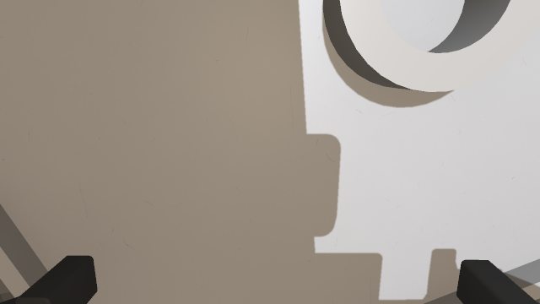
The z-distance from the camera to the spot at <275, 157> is 10 centimeters.
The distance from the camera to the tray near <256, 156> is 10 centimeters.
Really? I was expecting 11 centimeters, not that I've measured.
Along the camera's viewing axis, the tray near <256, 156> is 10 centimeters out.
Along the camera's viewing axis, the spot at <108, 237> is 11 centimeters out.
